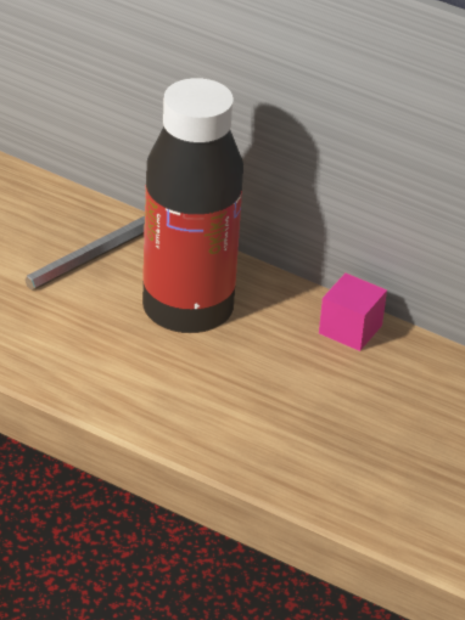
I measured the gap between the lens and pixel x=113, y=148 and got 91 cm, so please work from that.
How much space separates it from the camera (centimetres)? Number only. 91
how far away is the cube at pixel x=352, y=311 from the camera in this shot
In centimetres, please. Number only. 84
